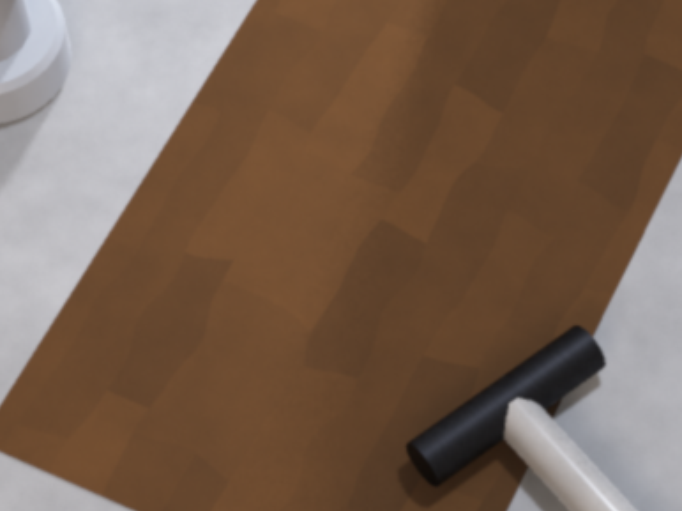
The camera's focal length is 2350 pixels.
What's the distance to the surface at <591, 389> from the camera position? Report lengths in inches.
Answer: 48.2 inches
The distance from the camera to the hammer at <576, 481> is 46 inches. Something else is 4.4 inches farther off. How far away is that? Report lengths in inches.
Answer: 50.4 inches
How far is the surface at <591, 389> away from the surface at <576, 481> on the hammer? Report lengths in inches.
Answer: 2.8 inches
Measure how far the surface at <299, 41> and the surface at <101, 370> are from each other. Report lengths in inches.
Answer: 9.3 inches
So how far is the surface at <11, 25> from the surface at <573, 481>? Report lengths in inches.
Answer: 15.7 inches
